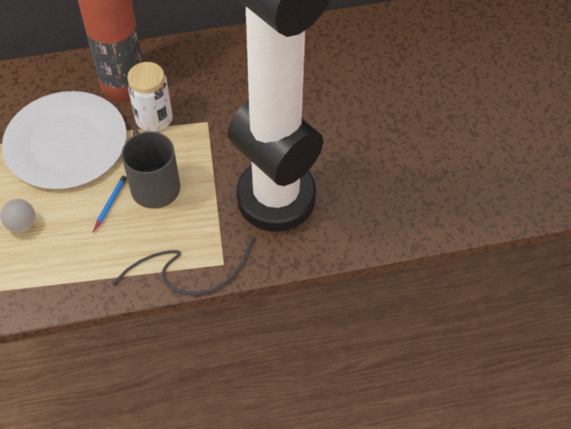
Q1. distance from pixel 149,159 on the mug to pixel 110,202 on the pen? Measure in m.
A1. about 0.102 m

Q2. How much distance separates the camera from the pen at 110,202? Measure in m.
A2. about 1.54 m

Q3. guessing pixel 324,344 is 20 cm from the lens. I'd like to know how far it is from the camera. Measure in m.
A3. about 2.439 m

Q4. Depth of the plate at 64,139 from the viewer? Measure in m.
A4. about 1.623 m

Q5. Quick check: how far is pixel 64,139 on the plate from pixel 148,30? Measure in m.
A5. about 0.409 m

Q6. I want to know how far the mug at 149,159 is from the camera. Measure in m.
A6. about 1.566 m

